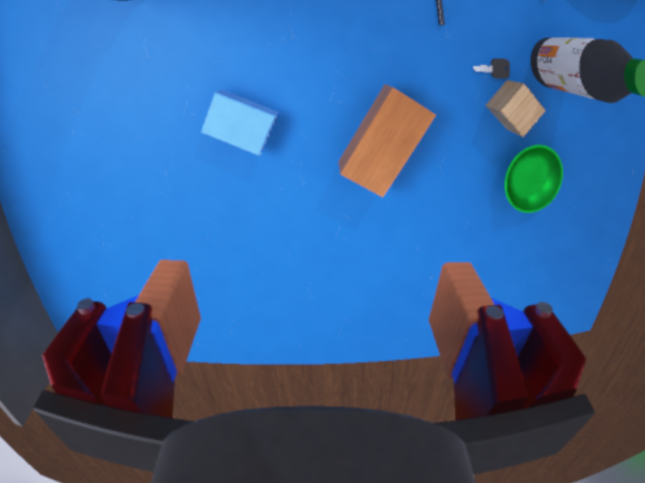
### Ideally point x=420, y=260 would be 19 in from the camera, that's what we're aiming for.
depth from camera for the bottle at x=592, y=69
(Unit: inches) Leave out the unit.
8.4

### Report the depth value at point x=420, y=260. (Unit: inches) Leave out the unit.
16.7

